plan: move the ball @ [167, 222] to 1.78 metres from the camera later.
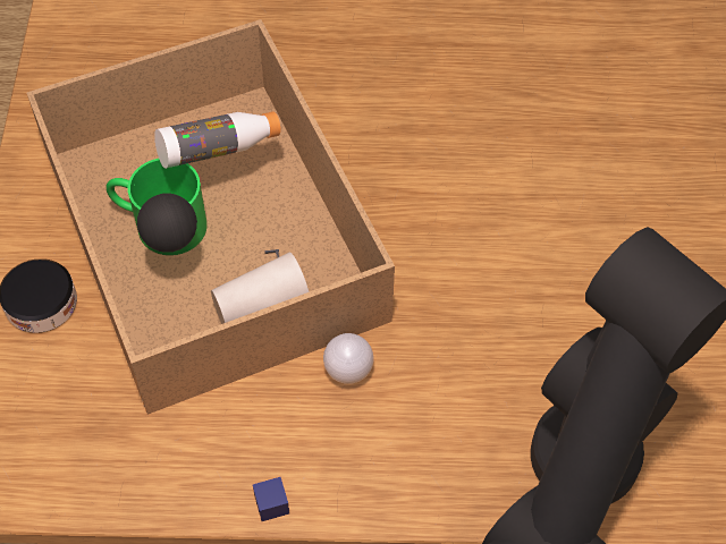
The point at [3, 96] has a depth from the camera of 2.5 metres.
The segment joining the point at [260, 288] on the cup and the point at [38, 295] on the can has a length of 0.26 metres.
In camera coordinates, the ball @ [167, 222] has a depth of 1.37 metres.
